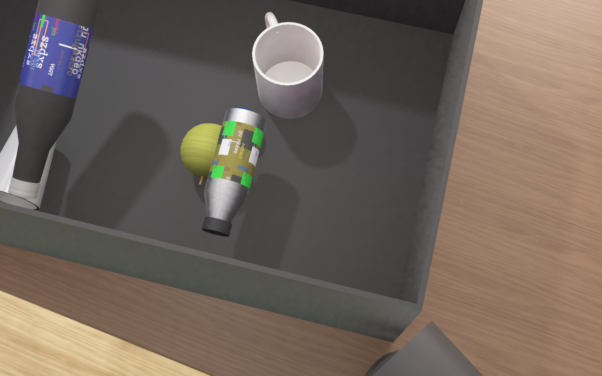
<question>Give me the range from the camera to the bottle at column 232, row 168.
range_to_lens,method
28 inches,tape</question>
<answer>28 inches.</answer>
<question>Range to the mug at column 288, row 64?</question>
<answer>Approx. 33.3 inches.</answer>
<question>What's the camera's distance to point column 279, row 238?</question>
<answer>Approx. 30.8 inches.</answer>
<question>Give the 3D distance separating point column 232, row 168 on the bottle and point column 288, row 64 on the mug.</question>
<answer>Approx. 7.6 inches.</answer>
